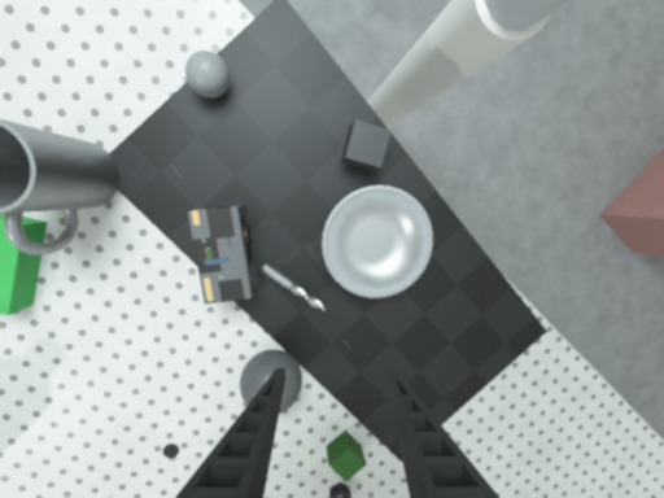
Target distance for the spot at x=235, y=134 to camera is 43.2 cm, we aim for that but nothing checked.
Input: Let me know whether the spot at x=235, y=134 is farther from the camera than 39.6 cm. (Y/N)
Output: N.
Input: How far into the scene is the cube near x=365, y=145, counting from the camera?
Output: Approximately 32.4 cm.
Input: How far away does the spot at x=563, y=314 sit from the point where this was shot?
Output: Approximately 123.6 cm.
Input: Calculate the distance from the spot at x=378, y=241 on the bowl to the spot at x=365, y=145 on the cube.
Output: Approximately 10.8 cm.
